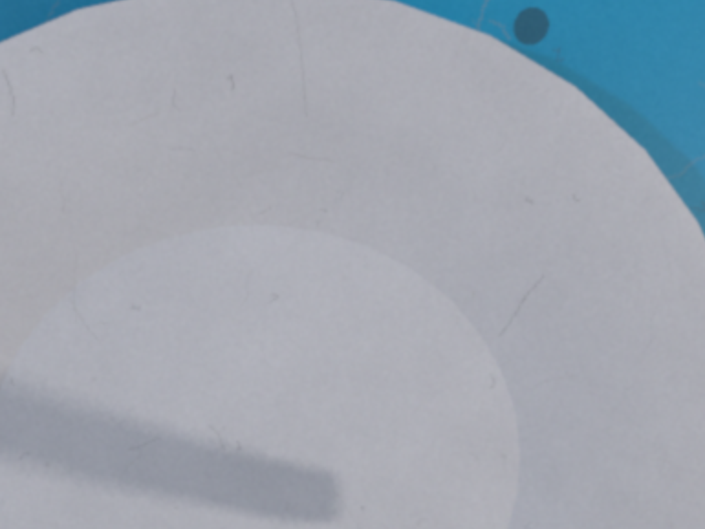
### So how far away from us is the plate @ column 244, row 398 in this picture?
roughly 17.1 cm

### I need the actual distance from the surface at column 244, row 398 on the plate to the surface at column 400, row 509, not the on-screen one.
roughly 4 cm

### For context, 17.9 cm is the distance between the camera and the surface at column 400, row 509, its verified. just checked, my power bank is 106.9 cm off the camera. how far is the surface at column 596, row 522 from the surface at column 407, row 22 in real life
roughly 10.1 cm

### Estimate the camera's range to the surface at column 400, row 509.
17.9 cm

